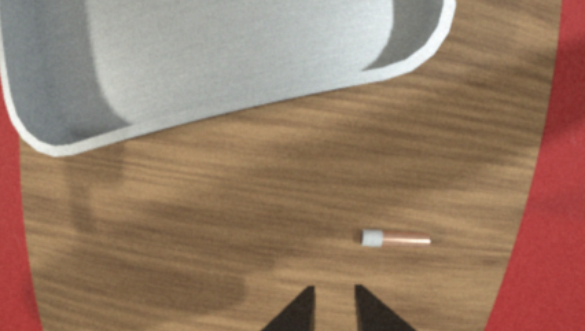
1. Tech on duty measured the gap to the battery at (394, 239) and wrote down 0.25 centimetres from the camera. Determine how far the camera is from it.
That 0.25 centimetres doesn't fit this picture. I'd estimate 22.8 centimetres.
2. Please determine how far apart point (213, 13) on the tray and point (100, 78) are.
8.5 centimetres
